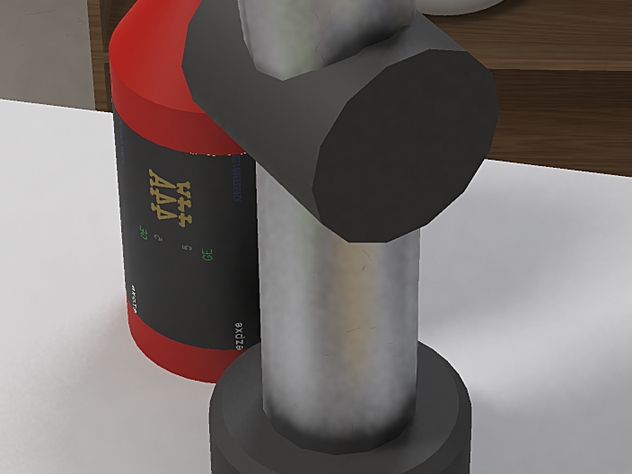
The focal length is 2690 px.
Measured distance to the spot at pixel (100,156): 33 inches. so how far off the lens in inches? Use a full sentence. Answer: Along the camera's viewing axis, the spot at pixel (100,156) is 33 inches out.
